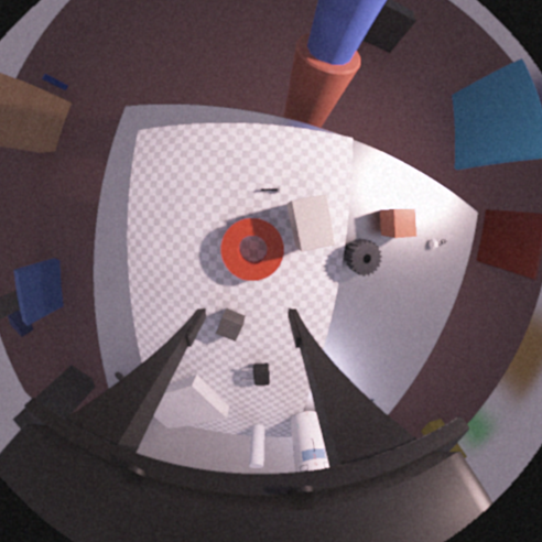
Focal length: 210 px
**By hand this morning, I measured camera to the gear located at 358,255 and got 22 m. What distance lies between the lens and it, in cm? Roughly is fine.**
Roughly 22 centimeters. The 22 m figure must have the wrong number or unit.

